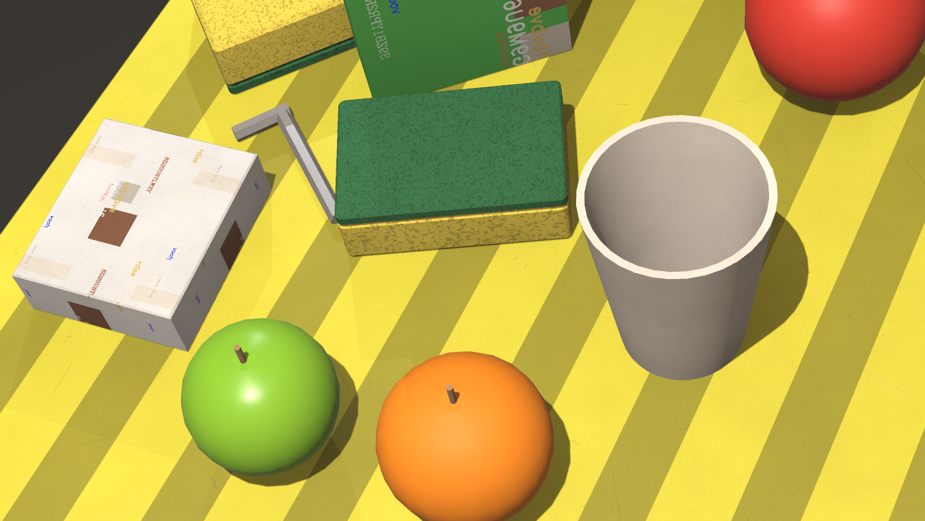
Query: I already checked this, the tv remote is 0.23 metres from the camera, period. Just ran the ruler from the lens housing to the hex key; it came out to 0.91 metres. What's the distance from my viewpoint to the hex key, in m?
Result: 0.91 metres.
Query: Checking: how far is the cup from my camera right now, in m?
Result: About 0.81 metres.
